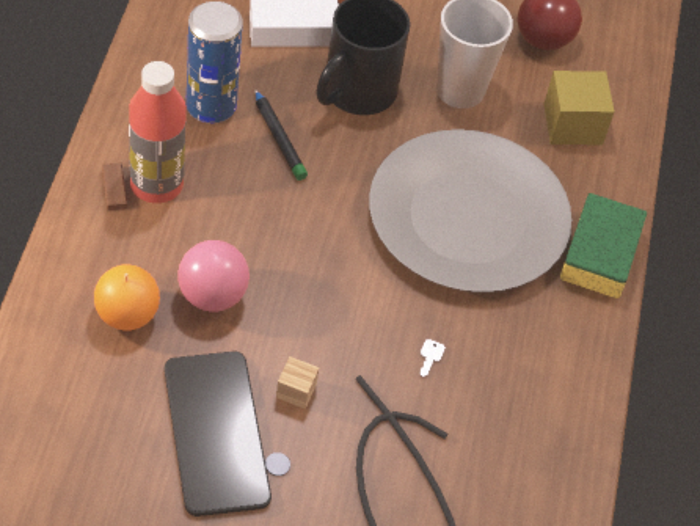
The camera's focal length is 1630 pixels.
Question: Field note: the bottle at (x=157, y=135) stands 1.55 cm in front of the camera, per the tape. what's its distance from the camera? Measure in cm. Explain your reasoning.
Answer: 1.55 cm can't be right, so I'll go by the picture.
True size: about 5.2 cm
Edge pixels: (129, 131), (184, 131)
Size in the image = 184 - 129 = 55 px
Depth = focal length * true size / size in the image = 1630 * 5.2 / 55 = 154.1 cm
